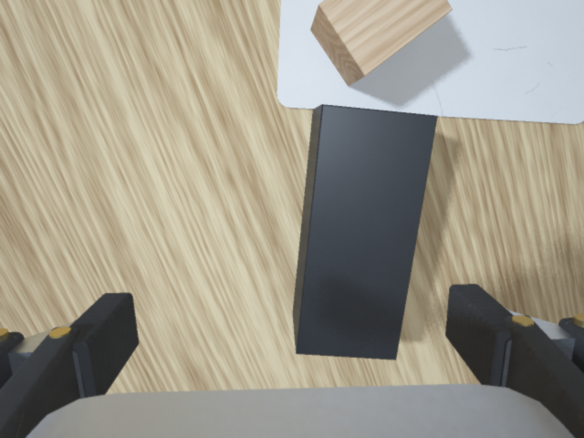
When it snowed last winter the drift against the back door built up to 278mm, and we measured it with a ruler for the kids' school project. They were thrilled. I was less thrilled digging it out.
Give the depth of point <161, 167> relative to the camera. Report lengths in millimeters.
283

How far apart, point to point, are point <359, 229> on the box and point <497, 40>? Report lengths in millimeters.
168

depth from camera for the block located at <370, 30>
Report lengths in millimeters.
213

